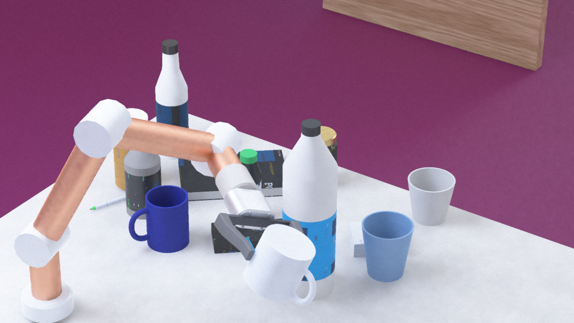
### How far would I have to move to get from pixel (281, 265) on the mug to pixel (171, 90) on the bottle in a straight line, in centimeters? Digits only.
70

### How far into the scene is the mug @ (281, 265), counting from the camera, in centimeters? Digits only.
228

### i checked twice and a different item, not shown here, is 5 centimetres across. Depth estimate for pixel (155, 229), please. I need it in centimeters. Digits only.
267

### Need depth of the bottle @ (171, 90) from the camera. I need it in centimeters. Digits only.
289

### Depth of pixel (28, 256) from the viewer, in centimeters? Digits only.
246

